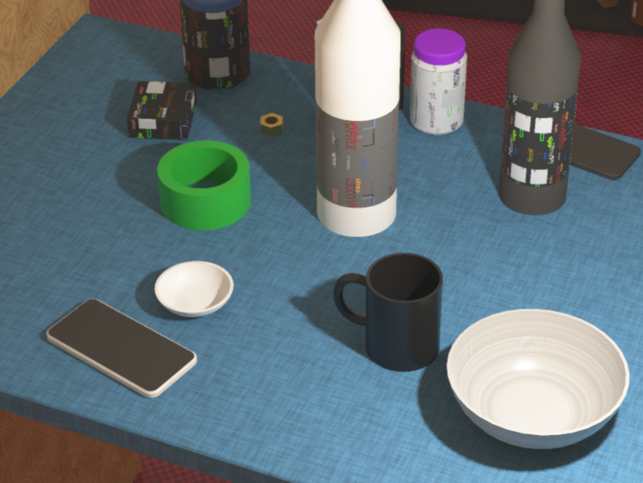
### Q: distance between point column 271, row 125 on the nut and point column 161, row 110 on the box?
0.13 m

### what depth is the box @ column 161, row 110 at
1.97 m

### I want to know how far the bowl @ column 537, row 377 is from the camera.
1.65 m

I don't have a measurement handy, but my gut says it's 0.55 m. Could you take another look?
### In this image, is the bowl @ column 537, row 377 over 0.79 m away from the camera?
yes

